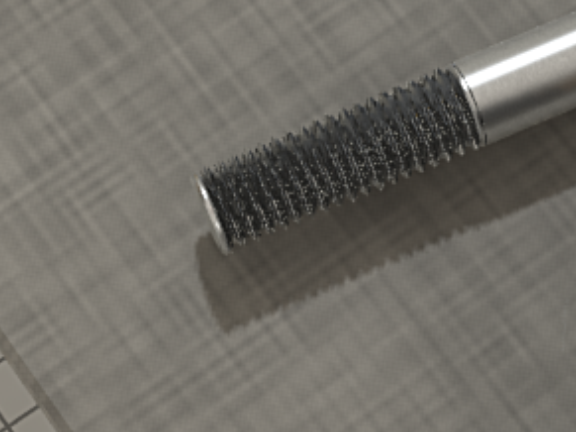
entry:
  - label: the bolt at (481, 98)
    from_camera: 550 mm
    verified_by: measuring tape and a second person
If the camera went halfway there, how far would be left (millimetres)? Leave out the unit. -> 275
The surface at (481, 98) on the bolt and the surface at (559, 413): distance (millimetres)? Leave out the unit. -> 72
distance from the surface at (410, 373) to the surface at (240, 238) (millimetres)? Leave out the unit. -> 48
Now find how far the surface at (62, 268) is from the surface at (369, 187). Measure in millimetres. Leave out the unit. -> 73
